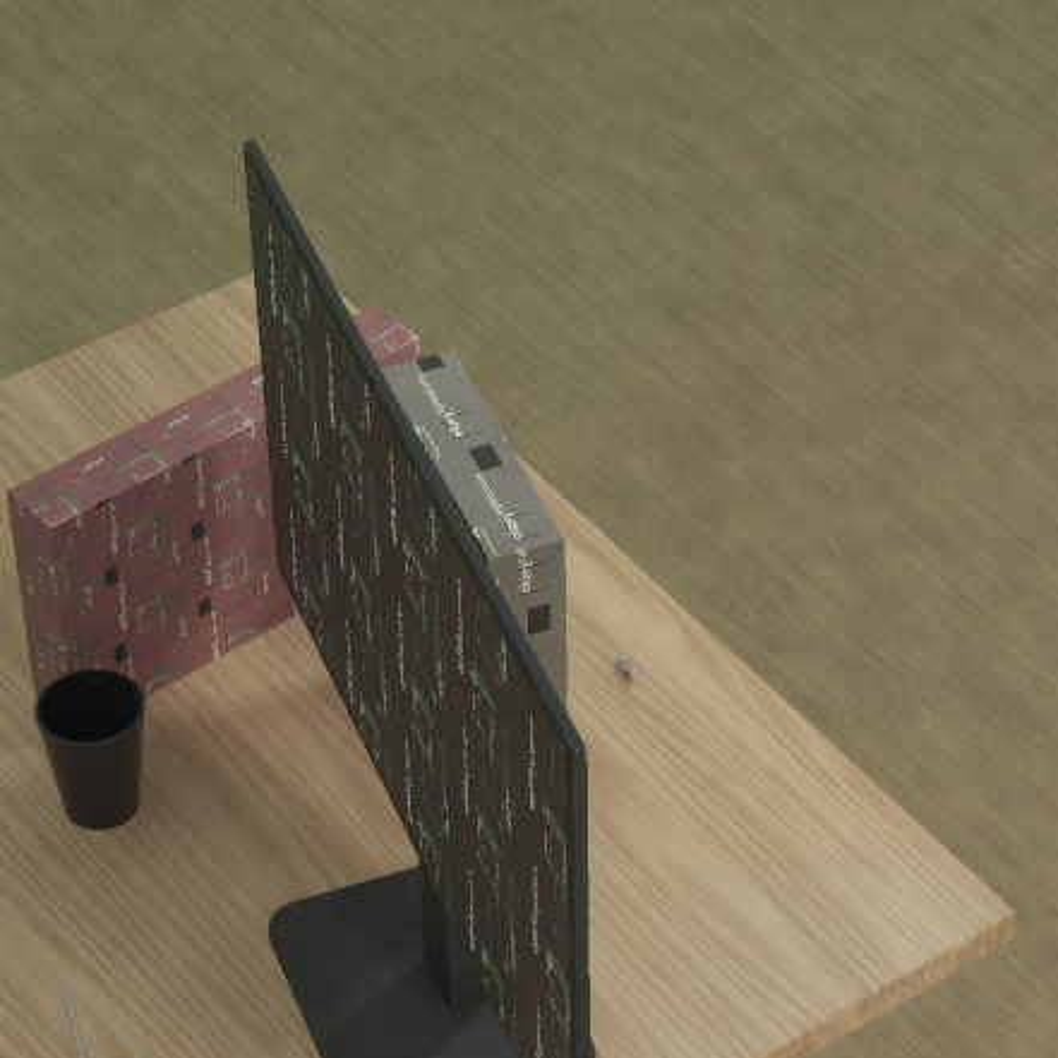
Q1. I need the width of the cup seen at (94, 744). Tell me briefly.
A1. It measures about 0.07 metres.

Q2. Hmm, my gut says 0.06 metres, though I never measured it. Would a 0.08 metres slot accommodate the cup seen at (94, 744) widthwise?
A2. yes

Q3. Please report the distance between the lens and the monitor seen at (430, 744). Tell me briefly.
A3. About 2.44 metres.

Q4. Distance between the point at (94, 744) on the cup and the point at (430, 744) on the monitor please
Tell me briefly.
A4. Roughly 0.36 metres.

